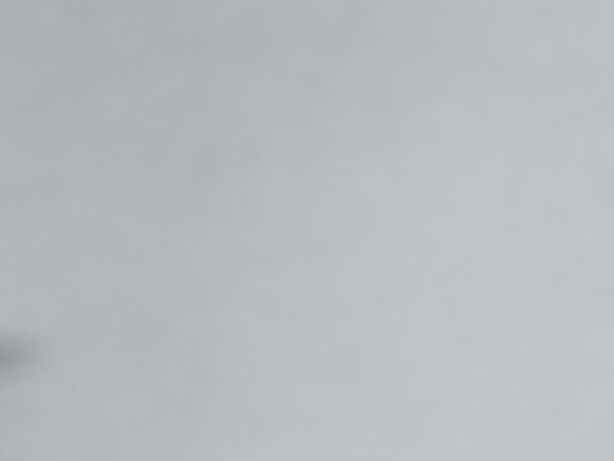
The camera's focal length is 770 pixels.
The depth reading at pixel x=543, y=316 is 0.128m.
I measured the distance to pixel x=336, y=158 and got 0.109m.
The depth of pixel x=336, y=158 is 0.109m.
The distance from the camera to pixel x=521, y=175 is 0.112m.
